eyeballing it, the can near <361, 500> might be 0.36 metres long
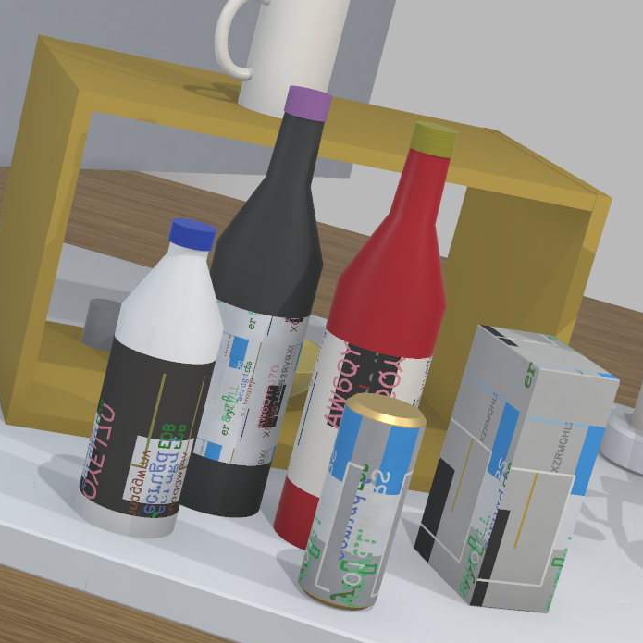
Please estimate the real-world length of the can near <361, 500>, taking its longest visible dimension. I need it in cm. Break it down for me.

Depth ≈ 124.0 cm
Endpoints: (333, 606), (390, 397)
Apparent size = √((390 - 333)² + (606 - 397)²) = 217 px
Focal length ≈ 1930 px
True size = depth × apparent size / focal length = 124.0 × 217 / 1930 = 13.9 cm
